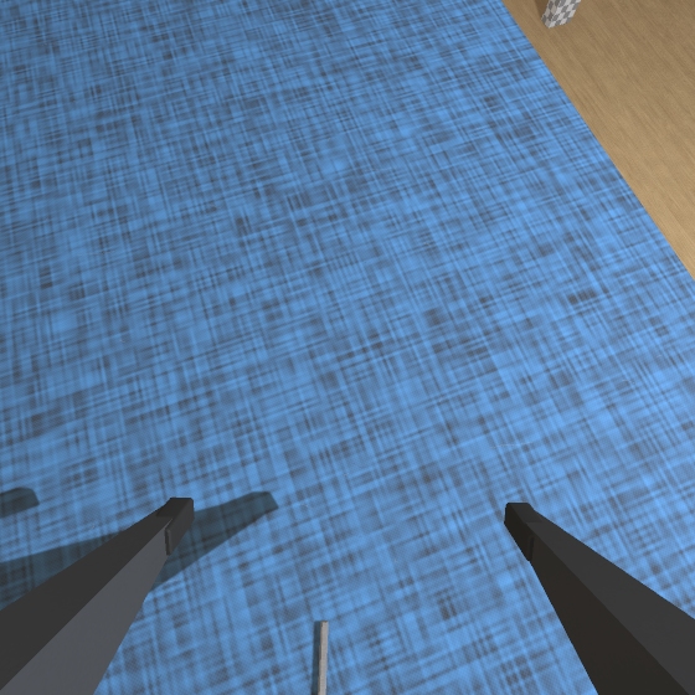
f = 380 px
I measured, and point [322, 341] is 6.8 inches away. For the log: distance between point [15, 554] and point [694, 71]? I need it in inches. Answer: 75.4 inches
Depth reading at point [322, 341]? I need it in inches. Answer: 6.8 inches from the camera.
